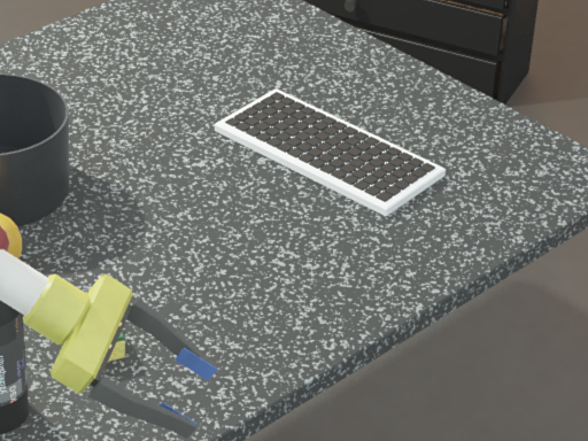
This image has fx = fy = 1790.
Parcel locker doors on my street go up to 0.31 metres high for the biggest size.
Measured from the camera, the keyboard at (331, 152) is 2.42 metres away.
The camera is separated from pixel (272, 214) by 2.33 metres.
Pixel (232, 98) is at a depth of 2.56 metres.
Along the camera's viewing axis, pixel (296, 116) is 2.5 metres out.
